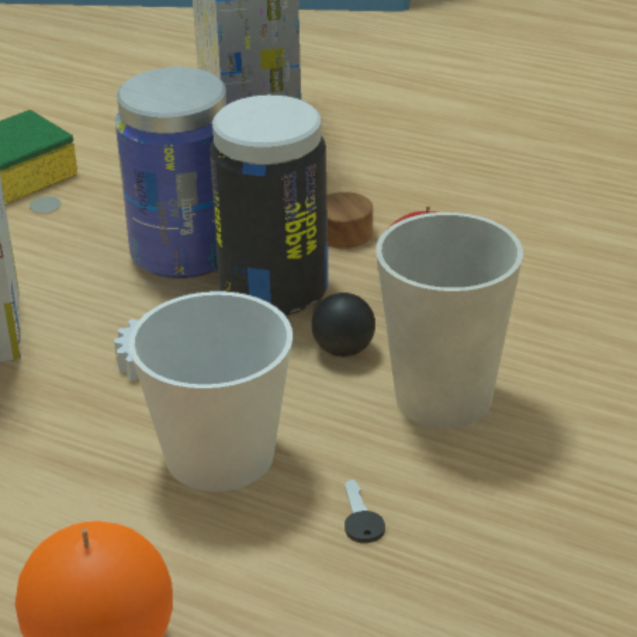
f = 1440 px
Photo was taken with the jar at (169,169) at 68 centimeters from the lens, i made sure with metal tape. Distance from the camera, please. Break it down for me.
Distance ≈ 68.0 cm (your figure)
No estimate is needed, so the answer is 68.0 cm.
